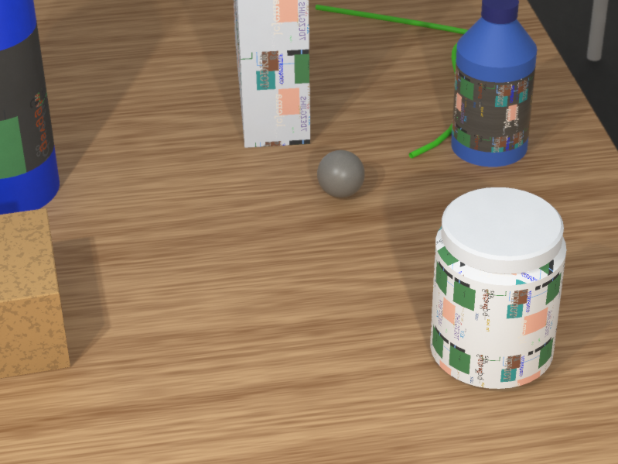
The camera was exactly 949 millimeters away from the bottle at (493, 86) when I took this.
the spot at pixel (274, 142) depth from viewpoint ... 1010 millimeters.
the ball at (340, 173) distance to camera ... 939 millimeters.
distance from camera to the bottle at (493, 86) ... 949 millimeters.
